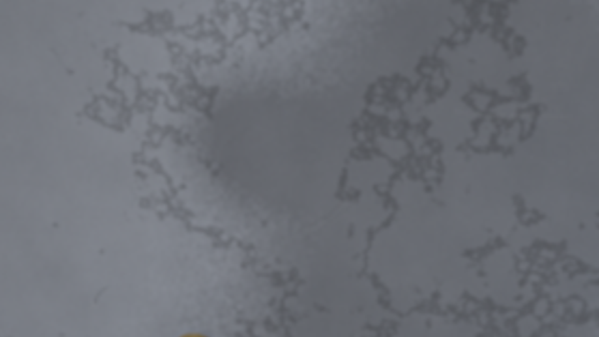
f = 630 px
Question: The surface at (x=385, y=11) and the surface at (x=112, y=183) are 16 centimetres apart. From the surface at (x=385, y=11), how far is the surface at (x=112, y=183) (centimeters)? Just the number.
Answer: 16

